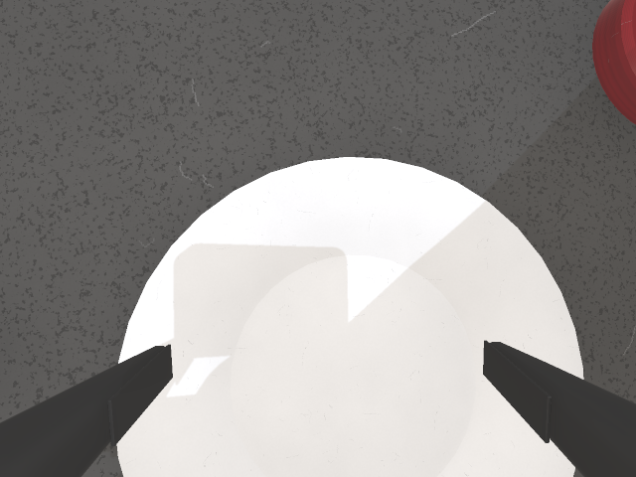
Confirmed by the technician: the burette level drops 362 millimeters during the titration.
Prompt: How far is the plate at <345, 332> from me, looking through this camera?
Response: Roughly 167 millimeters.

